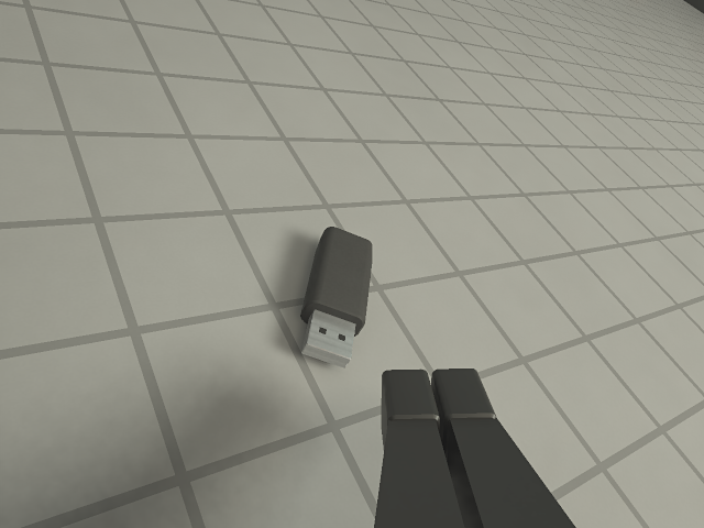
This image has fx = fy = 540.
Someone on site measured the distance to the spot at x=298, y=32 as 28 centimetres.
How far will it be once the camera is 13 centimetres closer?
15 centimetres

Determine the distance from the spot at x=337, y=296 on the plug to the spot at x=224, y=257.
3.5 centimetres

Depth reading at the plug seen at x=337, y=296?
14.8 centimetres

